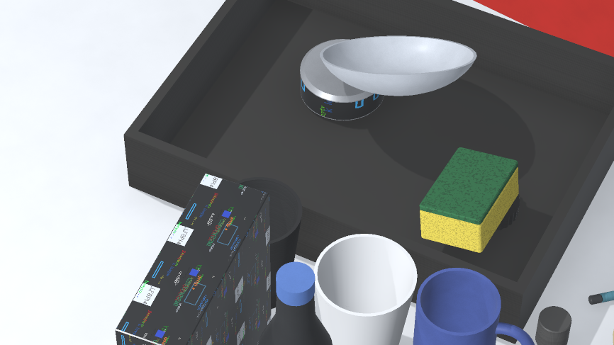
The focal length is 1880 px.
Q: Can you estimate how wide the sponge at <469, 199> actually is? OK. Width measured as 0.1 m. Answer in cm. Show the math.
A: Actual size ≈ 10.0 cm (your figure)
Answer: 10.0 cm
